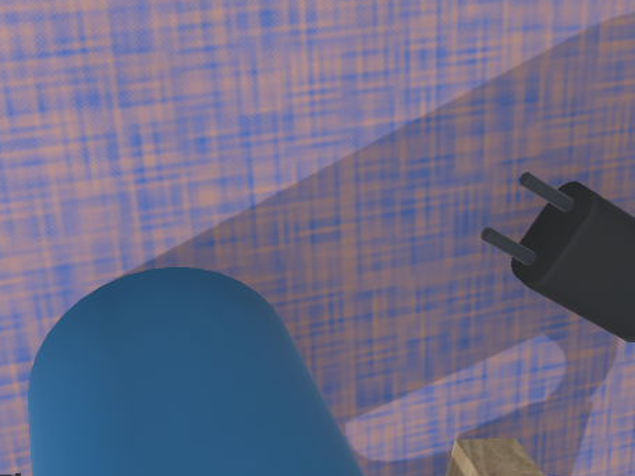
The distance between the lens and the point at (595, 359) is 33.7 centimeters.
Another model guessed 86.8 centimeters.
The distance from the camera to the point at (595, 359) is 33.7 centimeters.
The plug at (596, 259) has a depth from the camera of 29.3 centimeters.
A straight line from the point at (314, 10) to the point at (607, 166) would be 10.6 centimeters long.
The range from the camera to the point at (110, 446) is 21.6 centimeters.
